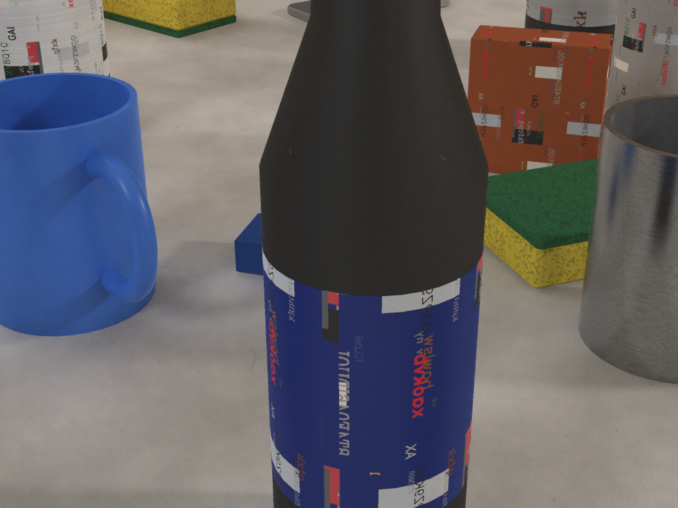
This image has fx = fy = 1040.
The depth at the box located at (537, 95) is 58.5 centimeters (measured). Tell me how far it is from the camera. 58.5 centimeters
